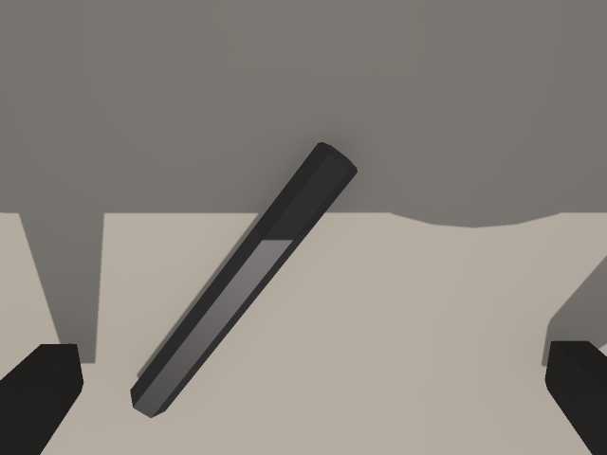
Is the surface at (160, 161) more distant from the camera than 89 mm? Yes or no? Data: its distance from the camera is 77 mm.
No
